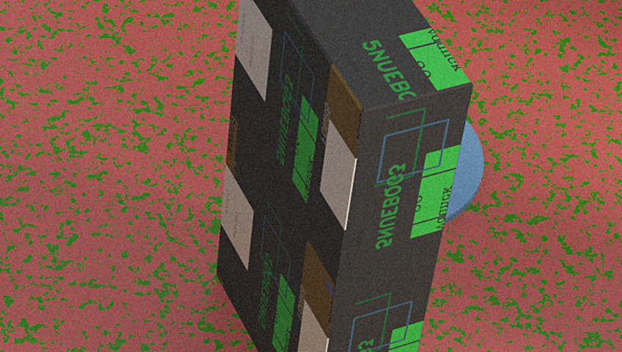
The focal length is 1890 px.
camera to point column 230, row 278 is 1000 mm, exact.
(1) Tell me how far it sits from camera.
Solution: 1000 mm
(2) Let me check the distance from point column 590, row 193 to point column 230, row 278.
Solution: 229 mm
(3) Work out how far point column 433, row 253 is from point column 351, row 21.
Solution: 123 mm
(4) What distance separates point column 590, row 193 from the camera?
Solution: 1094 mm
